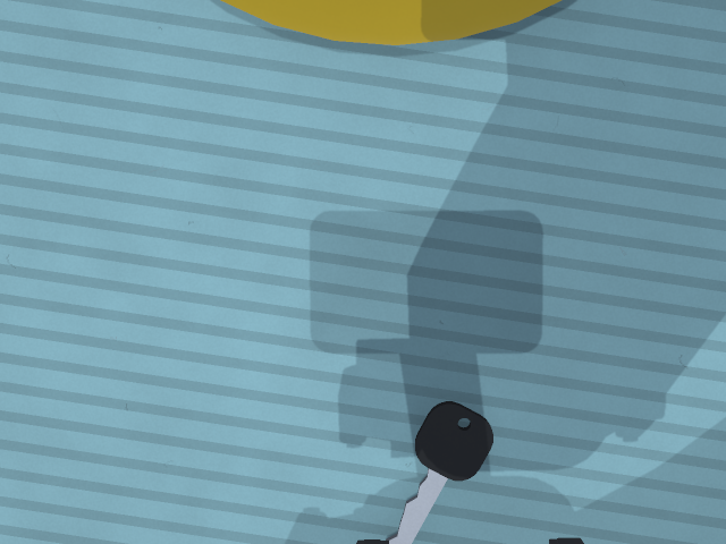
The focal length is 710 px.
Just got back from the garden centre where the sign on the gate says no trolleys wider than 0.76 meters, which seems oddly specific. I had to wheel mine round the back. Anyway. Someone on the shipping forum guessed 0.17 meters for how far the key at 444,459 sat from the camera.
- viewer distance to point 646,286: 0.213 meters.
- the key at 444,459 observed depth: 0.218 meters.
